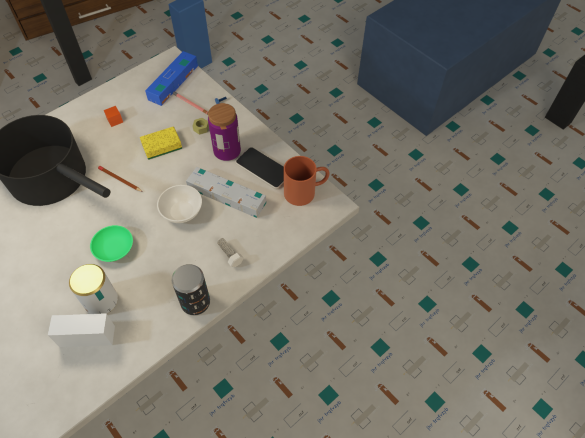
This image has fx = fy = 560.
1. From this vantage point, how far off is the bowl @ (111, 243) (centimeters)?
131.7 centimeters
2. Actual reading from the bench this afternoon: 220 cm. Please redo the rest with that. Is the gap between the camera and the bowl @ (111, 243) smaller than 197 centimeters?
no
